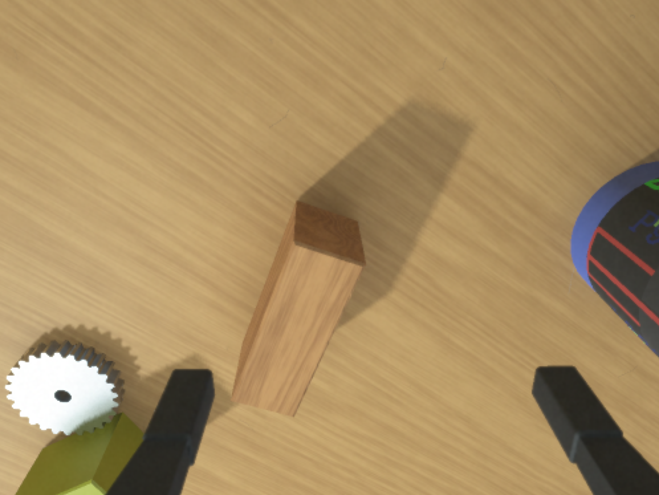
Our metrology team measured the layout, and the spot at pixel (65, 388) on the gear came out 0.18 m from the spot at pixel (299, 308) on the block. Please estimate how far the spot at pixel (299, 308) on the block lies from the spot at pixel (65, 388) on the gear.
0.18 m
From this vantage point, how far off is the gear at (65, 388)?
0.319 m from the camera.
